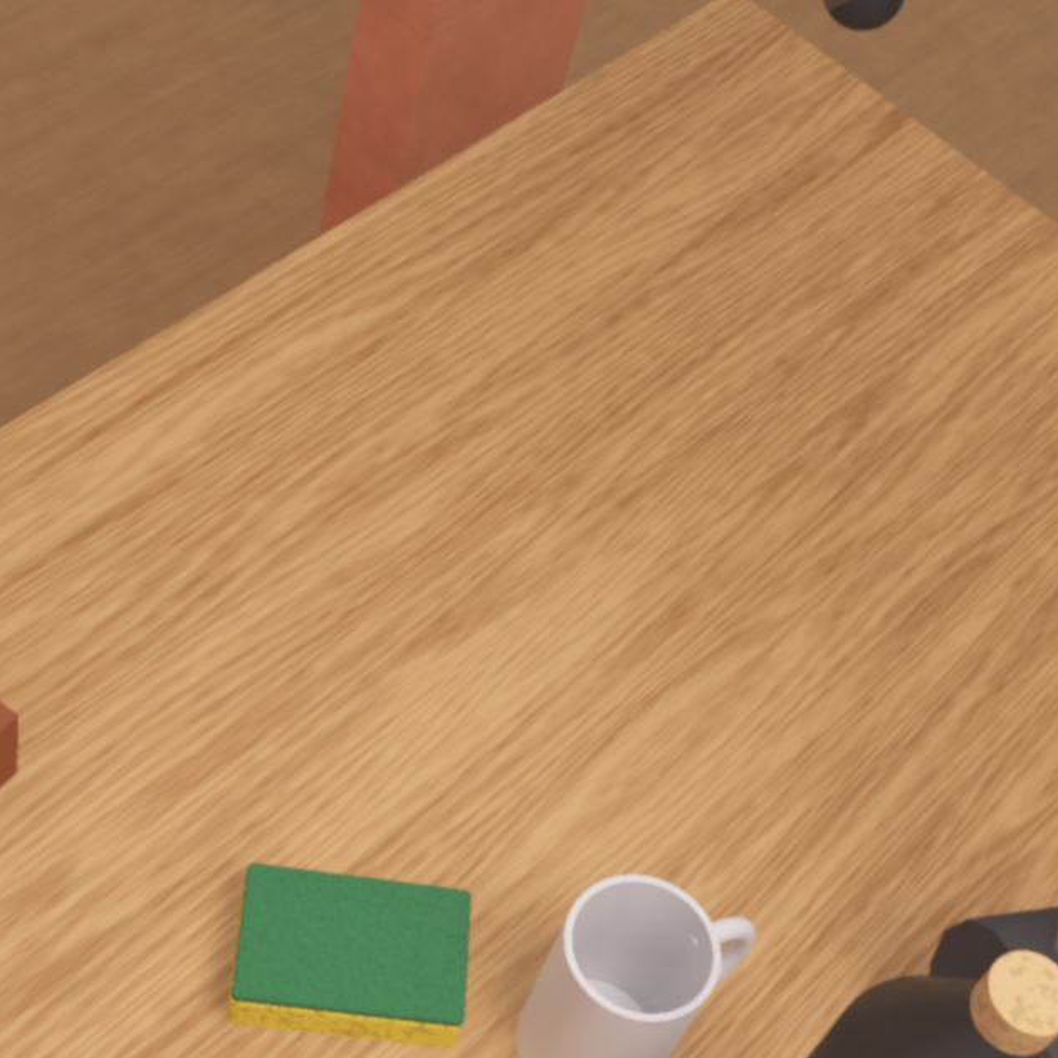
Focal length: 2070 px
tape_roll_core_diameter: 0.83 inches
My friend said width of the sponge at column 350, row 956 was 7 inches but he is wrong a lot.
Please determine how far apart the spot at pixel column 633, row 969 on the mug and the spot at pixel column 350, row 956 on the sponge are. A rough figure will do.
Around 5 inches
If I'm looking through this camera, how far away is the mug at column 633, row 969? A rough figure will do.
Around 38 inches
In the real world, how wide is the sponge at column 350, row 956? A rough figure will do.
Around 3 inches
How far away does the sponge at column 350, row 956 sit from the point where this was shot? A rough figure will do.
Around 37 inches
